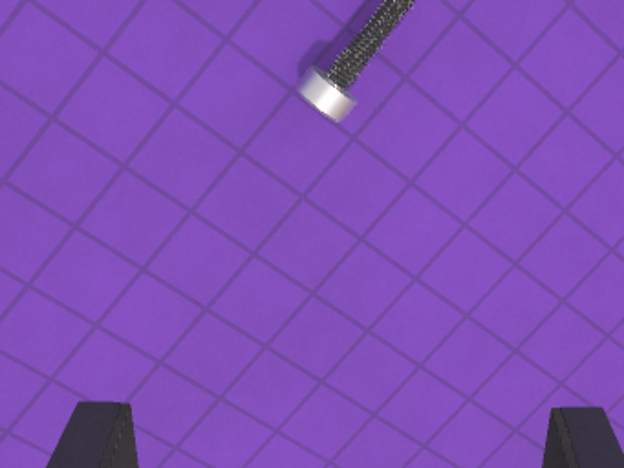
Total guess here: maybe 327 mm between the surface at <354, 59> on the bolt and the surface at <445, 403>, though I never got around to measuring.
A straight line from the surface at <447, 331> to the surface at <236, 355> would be 63 mm long.
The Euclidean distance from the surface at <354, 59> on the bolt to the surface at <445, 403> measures 118 mm.
